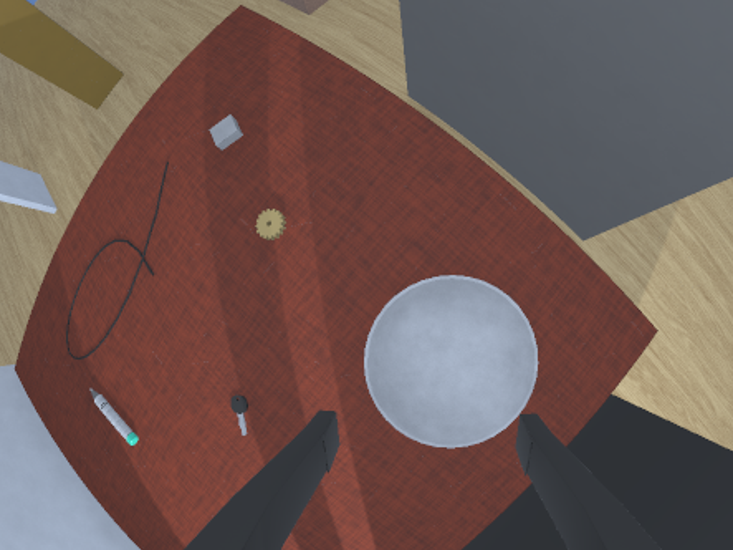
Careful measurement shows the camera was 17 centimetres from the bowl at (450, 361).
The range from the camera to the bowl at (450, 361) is 17 centimetres.
